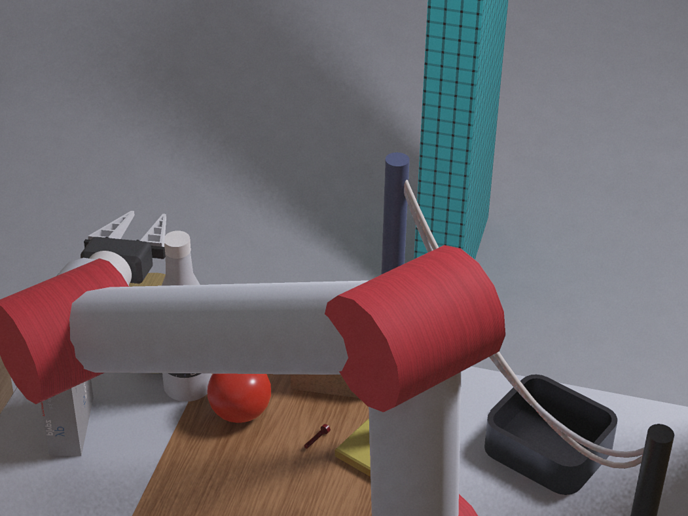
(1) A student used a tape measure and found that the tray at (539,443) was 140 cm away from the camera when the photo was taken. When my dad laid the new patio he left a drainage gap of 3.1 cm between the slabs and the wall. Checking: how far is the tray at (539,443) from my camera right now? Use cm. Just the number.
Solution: 140
